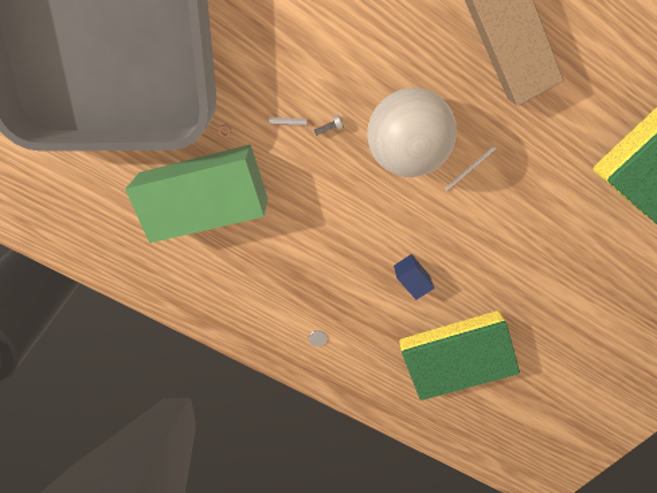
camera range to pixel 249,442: 190.4 cm
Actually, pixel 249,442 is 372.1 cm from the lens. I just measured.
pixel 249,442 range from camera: 372.1 cm
